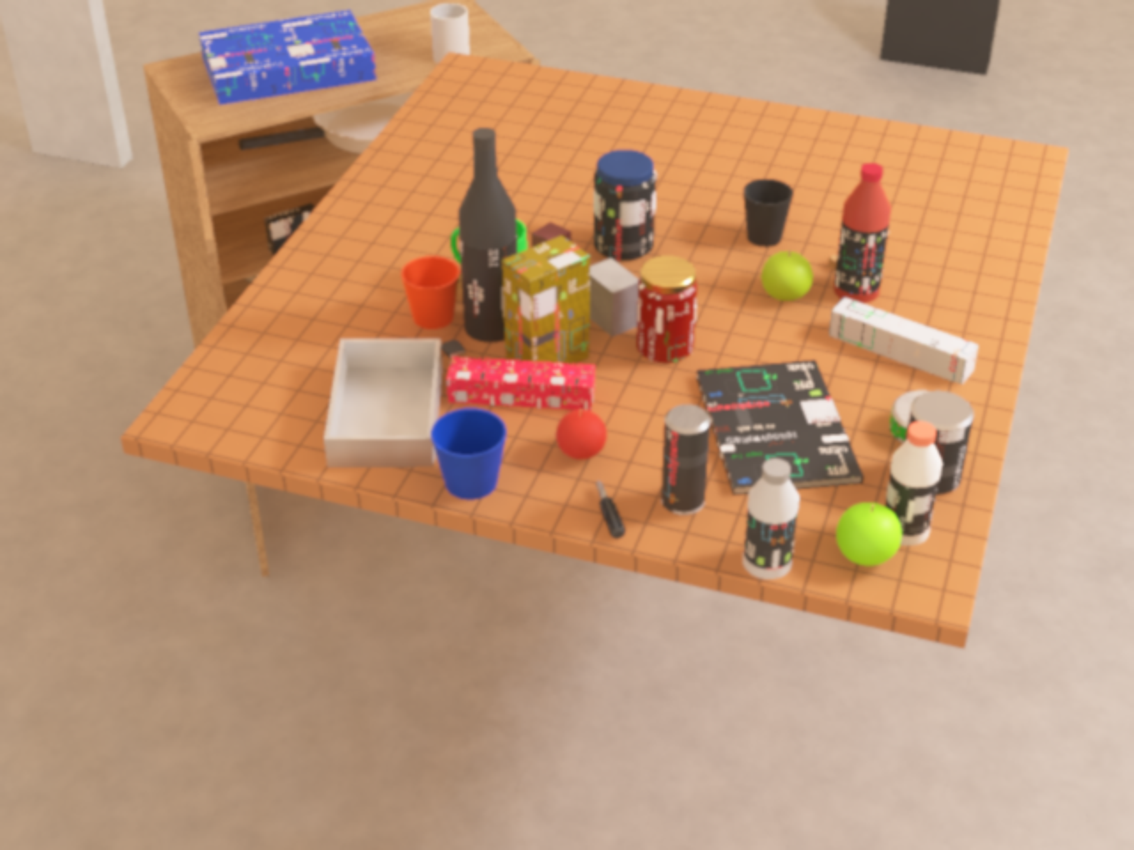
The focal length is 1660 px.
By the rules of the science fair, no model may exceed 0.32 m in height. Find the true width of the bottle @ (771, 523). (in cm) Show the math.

Depth ≈ 185.9 cm
Endpoints: (746, 516), (796, 521)
Size in pixels = sqrt((796 - 746)^2 + (521 - 516)^2) = 50 px
Physical size = depth * size in pixels / focal length = 185.9 * 50 / 1660 = 5.6 cm
